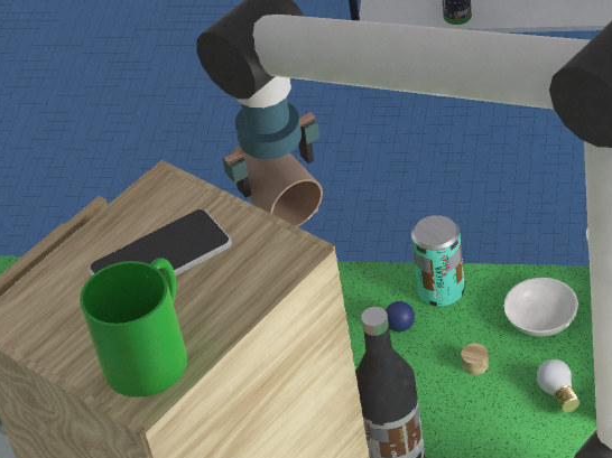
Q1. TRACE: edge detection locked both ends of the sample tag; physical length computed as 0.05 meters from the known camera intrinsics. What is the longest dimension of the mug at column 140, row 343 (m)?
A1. ~0.13 meters

